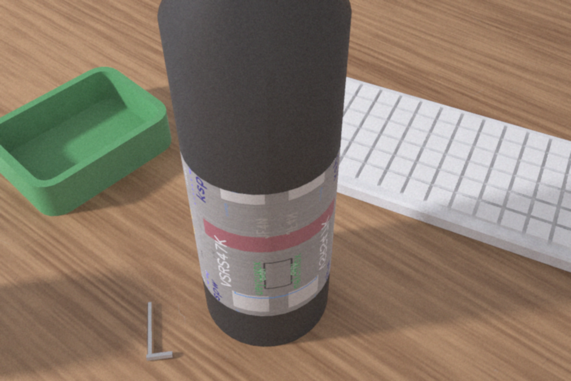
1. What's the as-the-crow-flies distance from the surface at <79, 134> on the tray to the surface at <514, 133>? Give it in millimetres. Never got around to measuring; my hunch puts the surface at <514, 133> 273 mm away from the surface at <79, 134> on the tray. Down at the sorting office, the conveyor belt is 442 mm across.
Measured in 3D, the distance from the surface at <79, 134> on the tray to the surface at <514, 133> is 379 mm.
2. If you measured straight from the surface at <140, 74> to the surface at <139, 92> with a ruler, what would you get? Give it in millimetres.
In the real scene, the surface at <140, 74> and the surface at <139, 92> are separated by 79 mm, point to point.
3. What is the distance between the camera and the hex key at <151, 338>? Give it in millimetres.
Seen from the camera, the hex key at <151, 338> lies at a depth of 437 mm.
